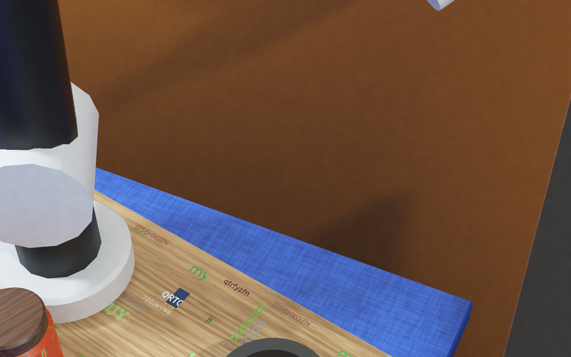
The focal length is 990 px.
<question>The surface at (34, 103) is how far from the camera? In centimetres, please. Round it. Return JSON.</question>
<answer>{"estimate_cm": 76}</answer>
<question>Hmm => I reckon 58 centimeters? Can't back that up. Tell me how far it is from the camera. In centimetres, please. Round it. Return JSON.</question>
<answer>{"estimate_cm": 76}</answer>
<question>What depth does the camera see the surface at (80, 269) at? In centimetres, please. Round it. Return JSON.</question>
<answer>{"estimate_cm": 91}</answer>
